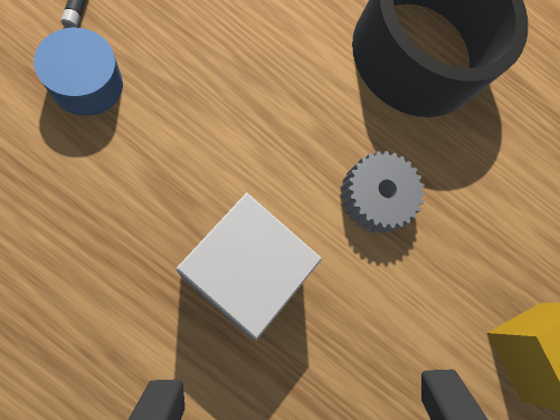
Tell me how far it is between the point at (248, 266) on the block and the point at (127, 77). A string stretched from the point at (248, 266) on the block to the point at (127, 77) would measure 14 cm.
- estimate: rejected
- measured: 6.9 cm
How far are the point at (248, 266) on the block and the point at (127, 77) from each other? Taking depth into account, the point at (248, 266) on the block and the point at (127, 77) are 6.9 cm apart.
